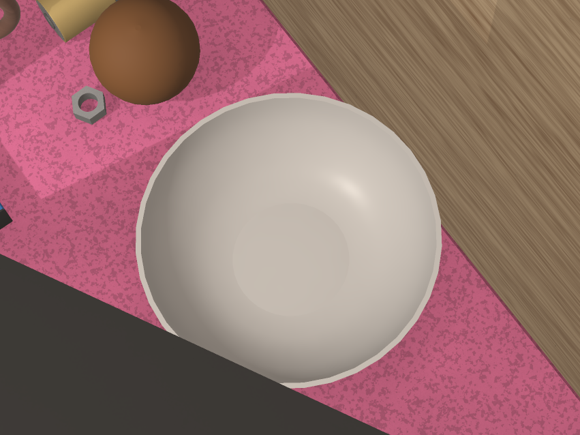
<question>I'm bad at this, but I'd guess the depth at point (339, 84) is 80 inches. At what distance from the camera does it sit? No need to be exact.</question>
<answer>It's roughly 62 inches from the lens.</answer>
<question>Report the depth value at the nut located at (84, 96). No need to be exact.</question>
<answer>The depth is 39 inches.</answer>
